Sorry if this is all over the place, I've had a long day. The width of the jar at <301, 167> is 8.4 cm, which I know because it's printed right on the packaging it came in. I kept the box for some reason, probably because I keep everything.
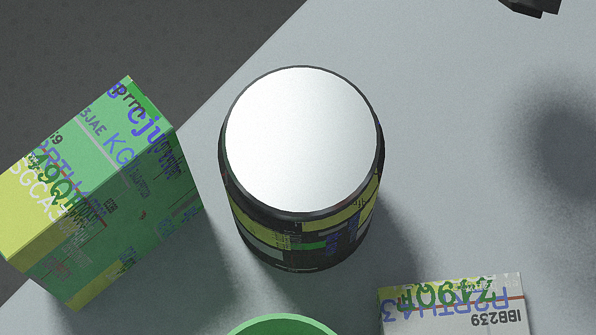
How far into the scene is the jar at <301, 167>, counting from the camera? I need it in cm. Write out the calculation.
Actual size ≈ 8.4 cm (from the question)
Edge pixels: (217, 152), (379, 184)
Size in the image = √((379 - 217)² + (184 - 152)²) = 165 px
Focal length ≈ 1180 px
Depth = focal length × actual size / size in the image = 1180 × 8.4 / 165 = 60.1 cm
